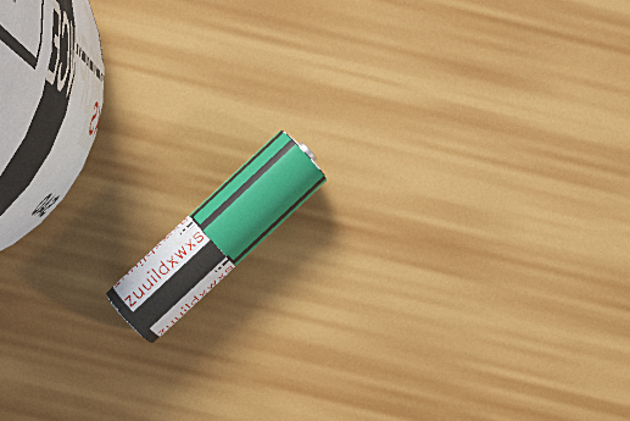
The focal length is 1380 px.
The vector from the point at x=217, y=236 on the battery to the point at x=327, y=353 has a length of 1.4 in.
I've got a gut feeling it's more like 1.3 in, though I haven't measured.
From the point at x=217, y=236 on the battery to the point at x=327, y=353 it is 1.4 in.
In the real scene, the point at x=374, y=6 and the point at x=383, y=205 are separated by 1.7 in, point to point.
